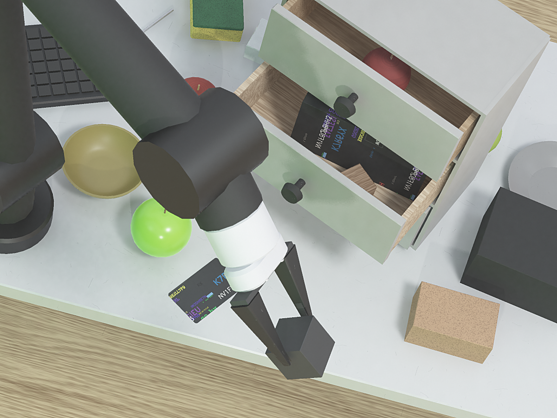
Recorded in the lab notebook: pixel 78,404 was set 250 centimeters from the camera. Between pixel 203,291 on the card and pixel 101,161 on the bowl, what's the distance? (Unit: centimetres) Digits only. 20
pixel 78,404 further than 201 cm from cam Yes
